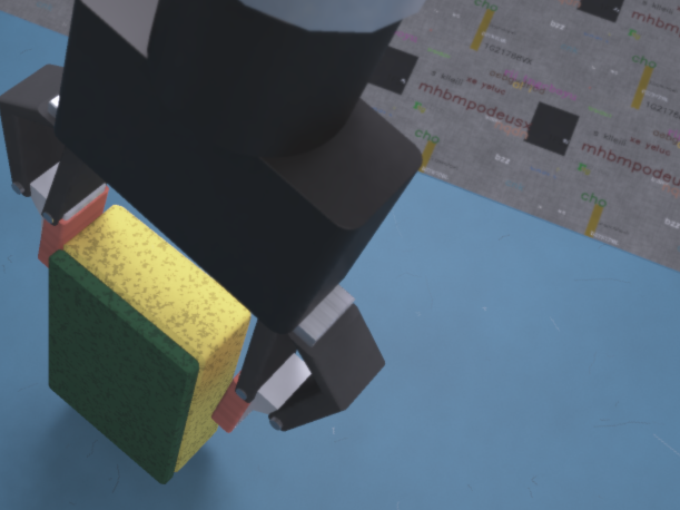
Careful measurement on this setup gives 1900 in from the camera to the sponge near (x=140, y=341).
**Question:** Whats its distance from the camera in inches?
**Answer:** It looks closer to 14.7 in, so I'd double-check that 1900 in.

